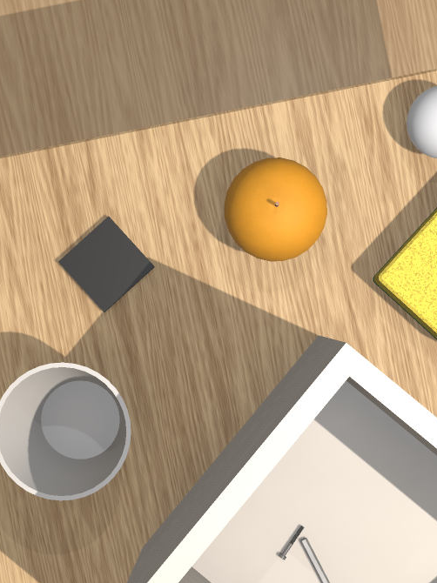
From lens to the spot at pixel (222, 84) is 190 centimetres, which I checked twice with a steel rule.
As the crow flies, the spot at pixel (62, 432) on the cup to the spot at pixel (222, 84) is 112 centimetres.
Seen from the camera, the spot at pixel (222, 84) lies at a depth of 190 centimetres.
